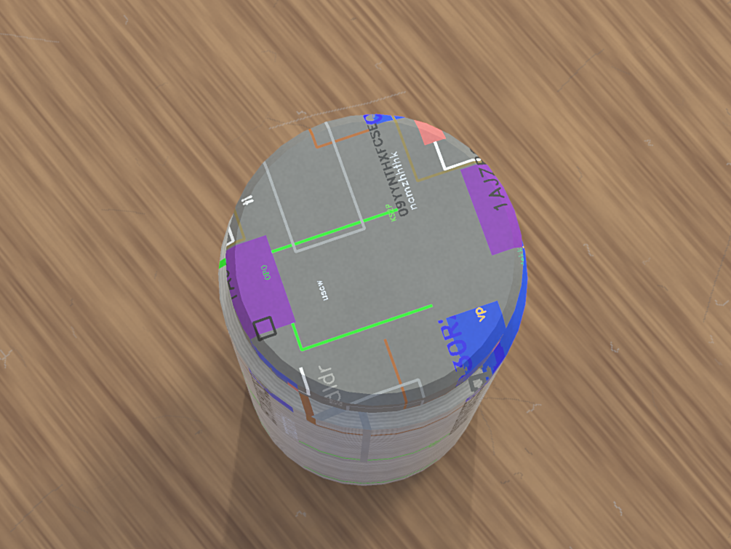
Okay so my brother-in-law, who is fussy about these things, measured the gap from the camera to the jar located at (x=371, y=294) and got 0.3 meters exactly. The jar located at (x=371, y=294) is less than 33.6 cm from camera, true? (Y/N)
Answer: Y.
